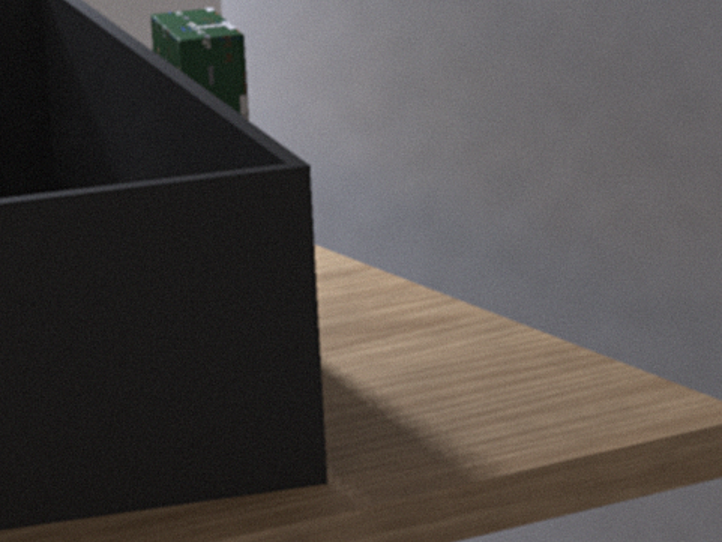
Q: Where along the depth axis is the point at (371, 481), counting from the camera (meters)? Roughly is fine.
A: 1.9 metres
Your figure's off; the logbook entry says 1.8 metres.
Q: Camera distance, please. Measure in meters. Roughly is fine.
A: 1.8 metres
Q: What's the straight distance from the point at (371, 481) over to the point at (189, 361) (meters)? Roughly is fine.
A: 0.1 metres
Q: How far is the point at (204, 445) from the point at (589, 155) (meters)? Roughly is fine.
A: 0.4 metres
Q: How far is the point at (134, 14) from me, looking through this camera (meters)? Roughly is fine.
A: 6.6 metres
